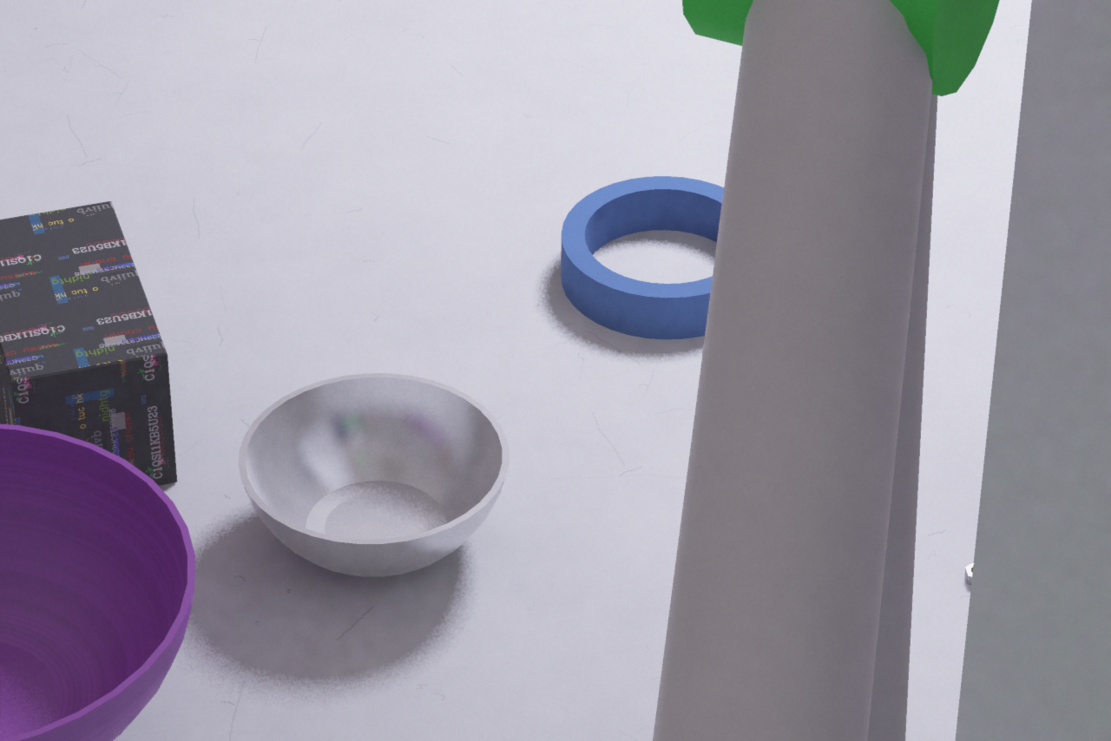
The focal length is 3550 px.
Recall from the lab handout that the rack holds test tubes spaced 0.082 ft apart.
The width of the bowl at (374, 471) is 0.4 ft.
